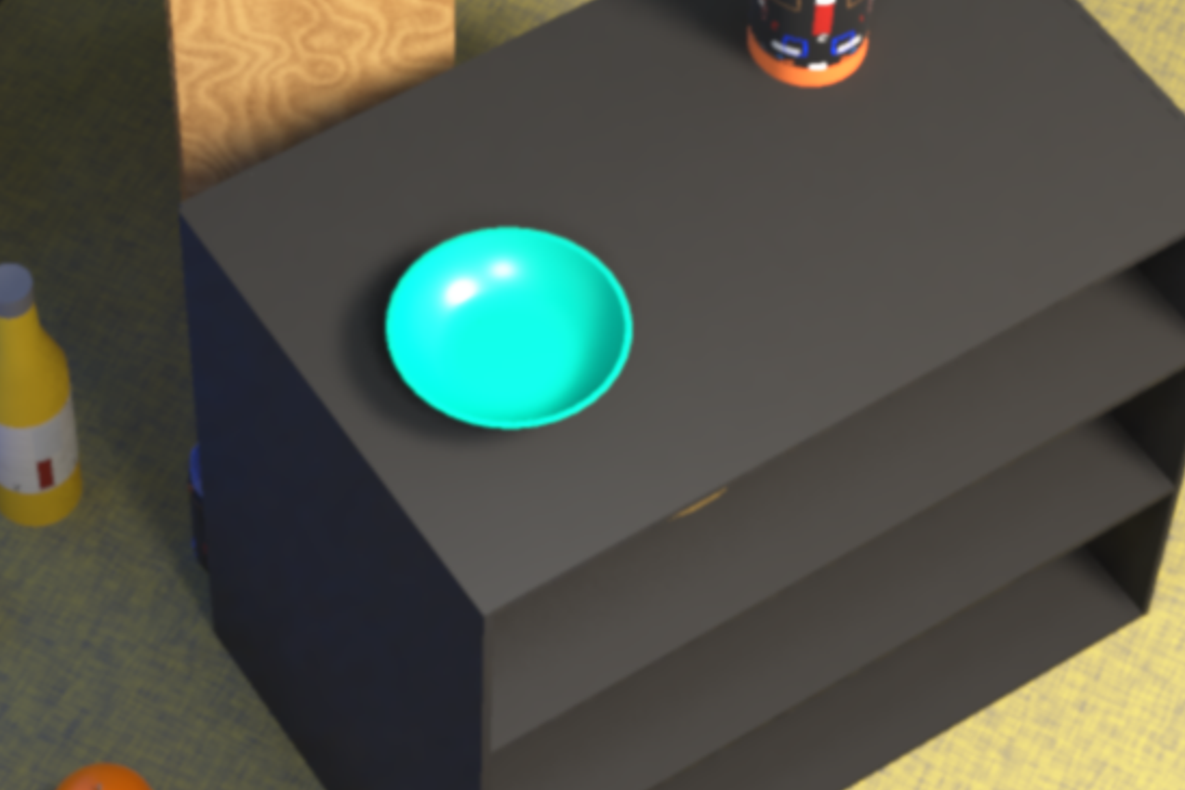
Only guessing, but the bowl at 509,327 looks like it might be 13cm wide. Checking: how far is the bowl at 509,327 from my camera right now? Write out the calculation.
True size: about 13.1 cm
Endpoints: (388, 327), (630, 327)
Apparent size = 630 - 388 = 242 px
Focal length: about 4180 px
Distance from the camera = focal length * true size / apparent size = 4180 * 13.1 / 242 = 226.3 cm
